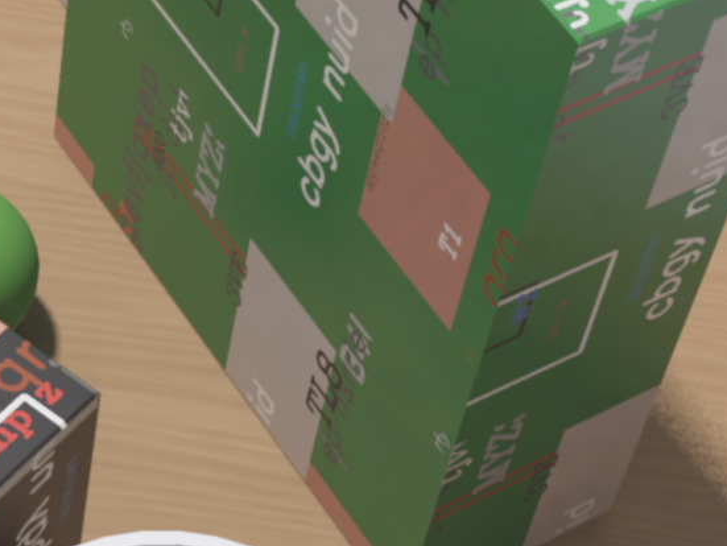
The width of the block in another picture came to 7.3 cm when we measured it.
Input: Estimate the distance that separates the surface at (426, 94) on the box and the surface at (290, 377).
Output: 12.4 cm
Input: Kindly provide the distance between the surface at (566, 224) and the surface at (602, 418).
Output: 9.5 cm
